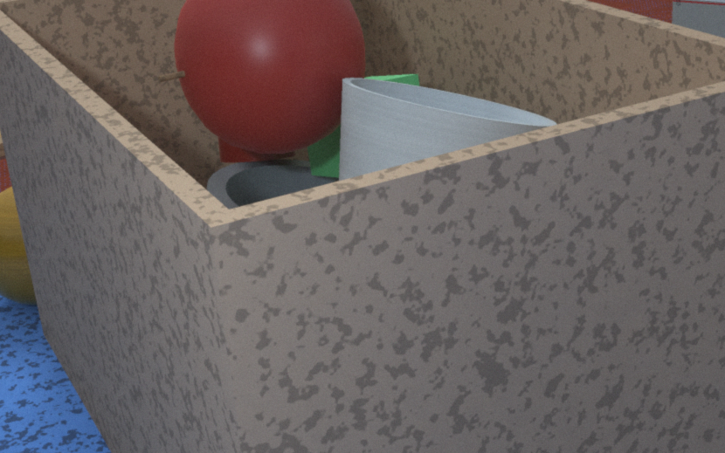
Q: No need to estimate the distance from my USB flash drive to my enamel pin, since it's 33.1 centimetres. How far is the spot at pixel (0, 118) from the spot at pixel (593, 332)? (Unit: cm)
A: 31.2 centimetres.
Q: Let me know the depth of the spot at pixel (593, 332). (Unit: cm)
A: 33.6 centimetres.
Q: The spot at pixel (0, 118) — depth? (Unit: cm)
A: 52.4 centimetres.
